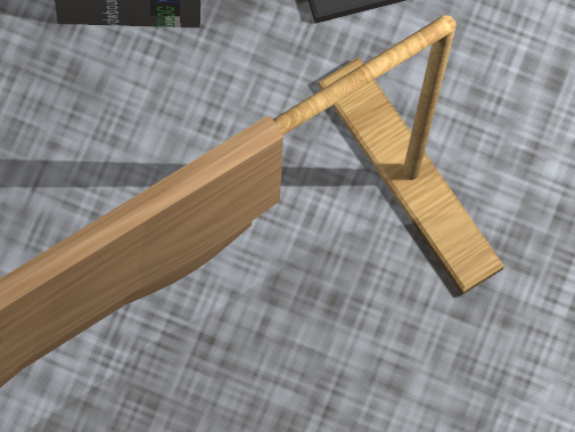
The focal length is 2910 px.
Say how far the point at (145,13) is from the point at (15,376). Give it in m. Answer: Straight line: 0.24 metres.
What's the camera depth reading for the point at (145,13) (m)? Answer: Estimated at 1.8 metres.
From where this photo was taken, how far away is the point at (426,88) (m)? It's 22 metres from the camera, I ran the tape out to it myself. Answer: I think there's been a mix-up: it looks like 1.63 metres, not 22 metres.
